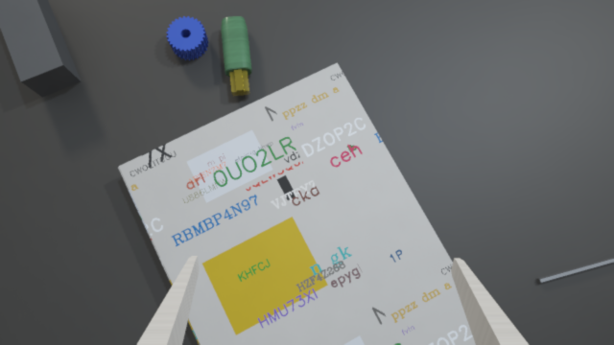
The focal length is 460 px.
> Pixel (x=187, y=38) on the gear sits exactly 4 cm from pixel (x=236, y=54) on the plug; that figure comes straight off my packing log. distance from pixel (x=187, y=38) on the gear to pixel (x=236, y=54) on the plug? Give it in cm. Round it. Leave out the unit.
4
